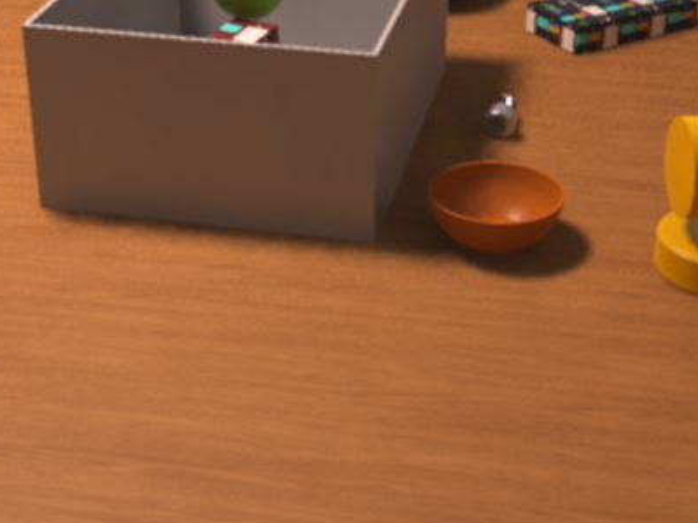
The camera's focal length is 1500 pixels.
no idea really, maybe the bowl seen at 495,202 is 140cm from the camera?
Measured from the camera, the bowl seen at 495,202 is 130.5cm away.
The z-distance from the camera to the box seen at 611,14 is 165.4cm.
